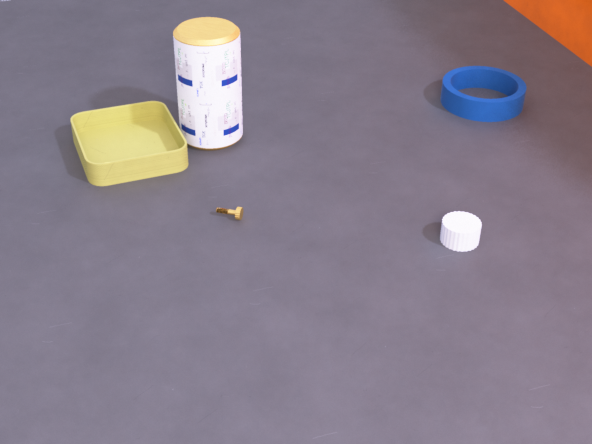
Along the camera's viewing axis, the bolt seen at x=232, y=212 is 812mm out.
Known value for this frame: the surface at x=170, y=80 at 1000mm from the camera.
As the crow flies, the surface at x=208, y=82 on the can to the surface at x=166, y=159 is 82mm.
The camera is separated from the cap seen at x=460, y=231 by 731mm.
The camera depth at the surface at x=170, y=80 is 1000mm.
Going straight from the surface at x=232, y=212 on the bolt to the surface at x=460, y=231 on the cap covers 196mm.
